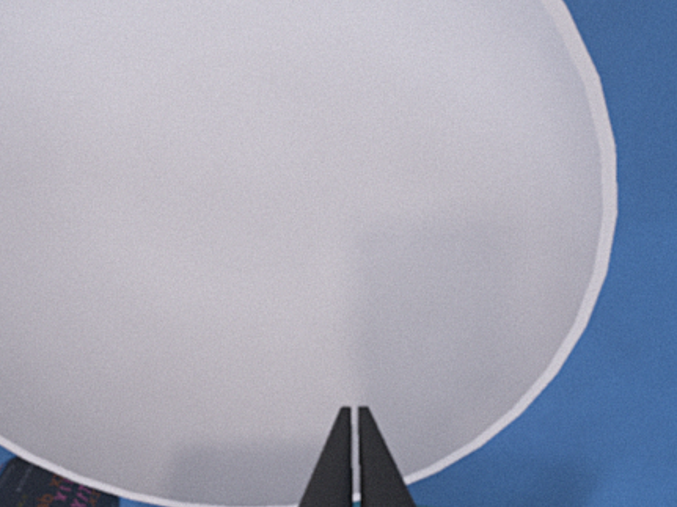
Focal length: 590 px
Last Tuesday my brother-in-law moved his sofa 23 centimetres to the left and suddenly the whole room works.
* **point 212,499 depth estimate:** 18.9 centimetres
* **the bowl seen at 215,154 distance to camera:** 17.9 centimetres
